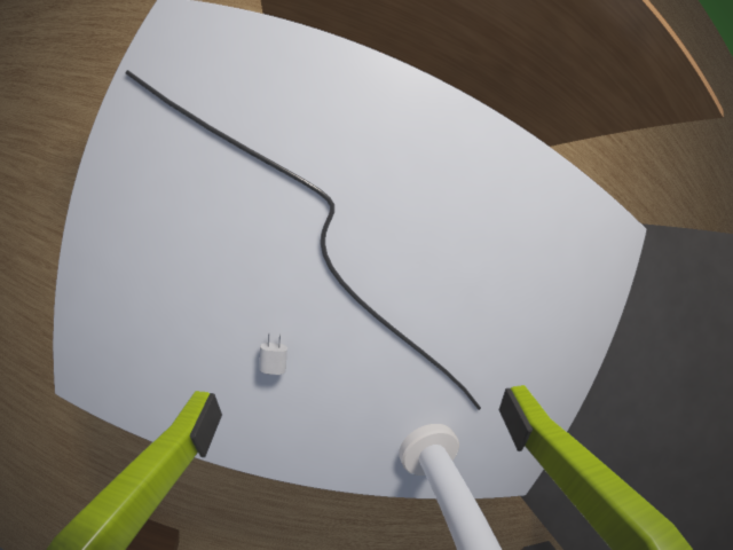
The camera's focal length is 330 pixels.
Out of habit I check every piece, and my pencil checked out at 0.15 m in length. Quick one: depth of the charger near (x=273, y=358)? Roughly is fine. 0.35 m
